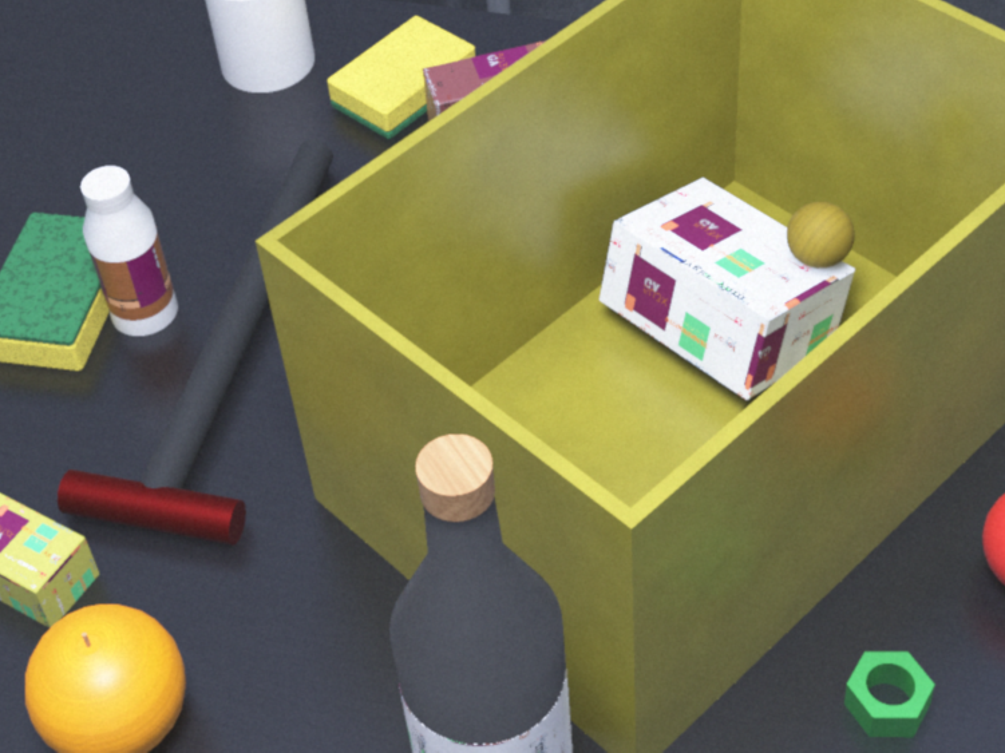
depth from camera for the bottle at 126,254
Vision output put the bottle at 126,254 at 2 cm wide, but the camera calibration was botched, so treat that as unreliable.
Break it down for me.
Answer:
Physical size ≈ 4.4 cm
Opposite edges: (92, 262), (158, 240)
Apparent size = √((158 − 92)² + (262 − 240)²) = 70 px
Focal length ≈ 1780 px
Distance = focal length × physical size ÷ apparent size = 1780 × 4.4 ÷ 70 = 111.9 cm
